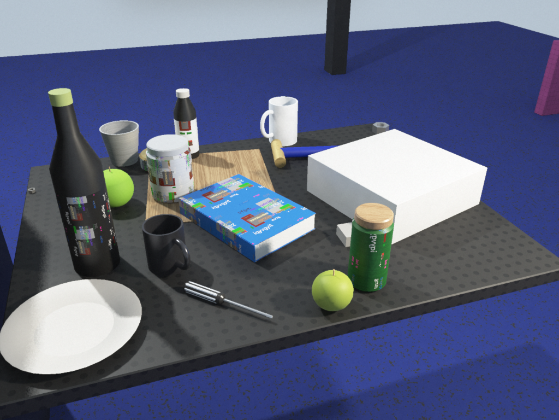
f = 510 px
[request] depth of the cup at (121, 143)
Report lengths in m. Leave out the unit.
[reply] 1.169
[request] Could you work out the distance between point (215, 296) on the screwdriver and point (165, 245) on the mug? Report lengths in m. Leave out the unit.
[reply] 0.12
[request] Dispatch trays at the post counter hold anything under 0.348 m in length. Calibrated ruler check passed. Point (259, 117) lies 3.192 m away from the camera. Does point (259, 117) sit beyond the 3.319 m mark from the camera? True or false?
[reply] False.
